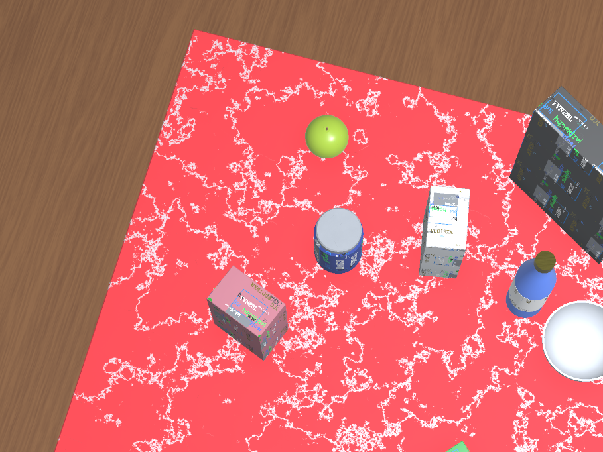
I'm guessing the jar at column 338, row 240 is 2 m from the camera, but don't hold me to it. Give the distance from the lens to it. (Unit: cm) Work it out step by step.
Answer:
True span ≈ 7.5 cm
Edge pixels: (314, 240), (362, 240)
Span in pixels = 362 − 314 = 48 px
Focal length ≈ 1440 px
Distance = focal length × true span / span in pixels = 1440 × 7.5 / 48 = 225.0 cm
